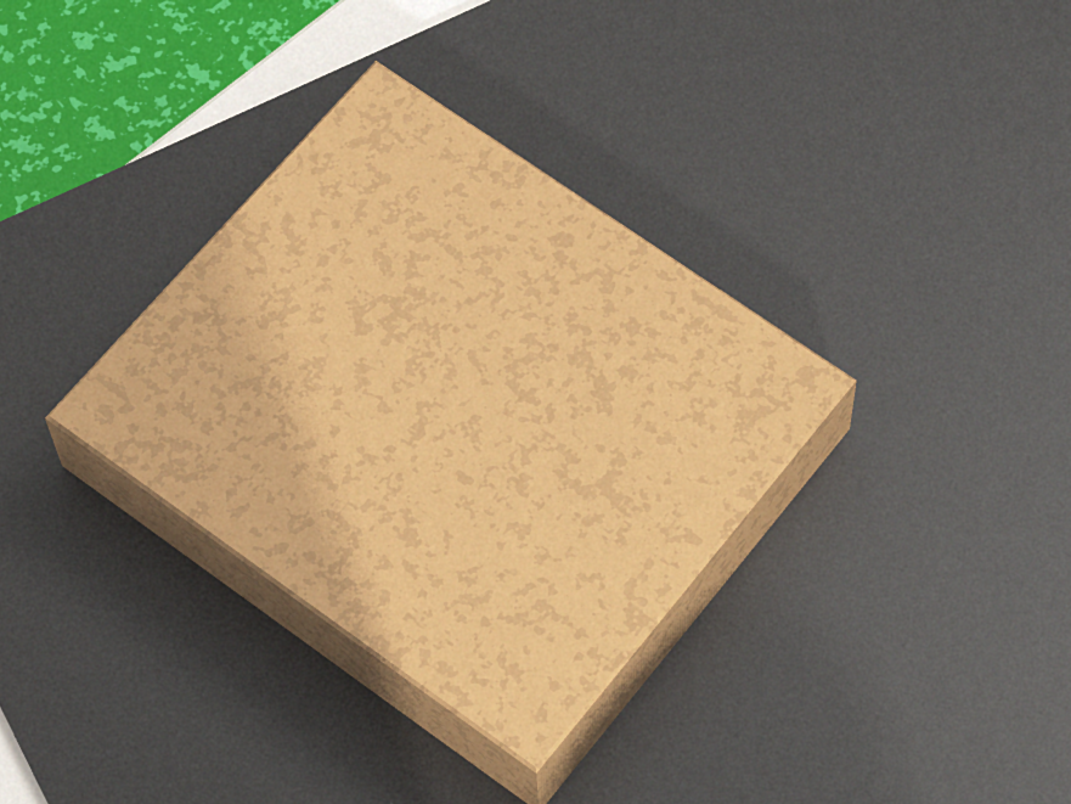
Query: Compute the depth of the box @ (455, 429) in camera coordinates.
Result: 72 centimetres.
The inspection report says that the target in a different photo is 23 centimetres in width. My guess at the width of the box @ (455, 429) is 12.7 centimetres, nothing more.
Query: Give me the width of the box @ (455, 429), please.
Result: Around 13.7 centimetres, I'd say.
